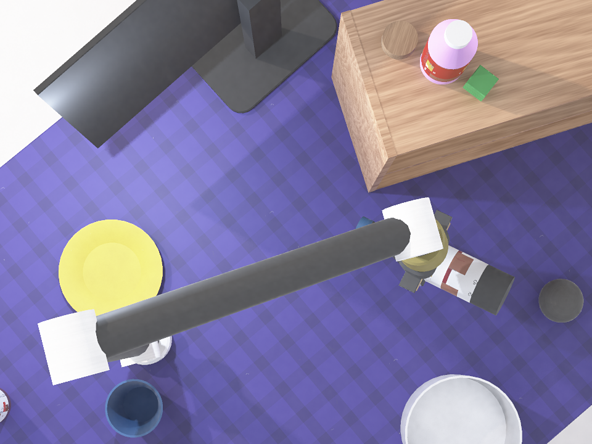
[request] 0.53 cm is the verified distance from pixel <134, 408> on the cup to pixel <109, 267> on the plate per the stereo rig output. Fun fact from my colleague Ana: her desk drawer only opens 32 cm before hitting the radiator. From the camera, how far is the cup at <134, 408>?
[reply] 169 cm
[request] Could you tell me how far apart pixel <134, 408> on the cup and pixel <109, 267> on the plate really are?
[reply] That 0.53 cm doesn't fit this picture. I'd estimate 22 cm.
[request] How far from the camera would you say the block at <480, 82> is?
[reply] 134 cm
